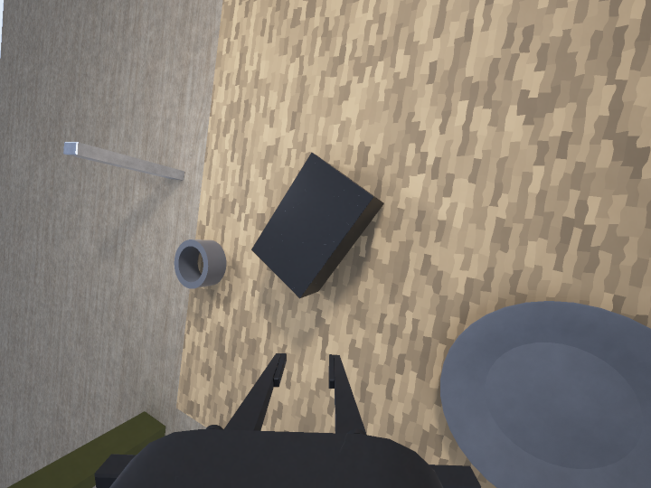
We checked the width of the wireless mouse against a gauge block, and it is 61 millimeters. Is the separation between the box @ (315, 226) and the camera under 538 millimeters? Yes
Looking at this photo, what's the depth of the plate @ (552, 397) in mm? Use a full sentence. The camera depth at the plate @ (552, 397) is 330 millimeters.
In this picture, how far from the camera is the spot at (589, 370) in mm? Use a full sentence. The spot at (589, 370) has a depth from the camera of 316 millimeters.
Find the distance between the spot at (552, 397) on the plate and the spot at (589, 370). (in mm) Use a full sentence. Between the spot at (552, 397) on the plate and the spot at (589, 370), the distance is 54 millimeters.
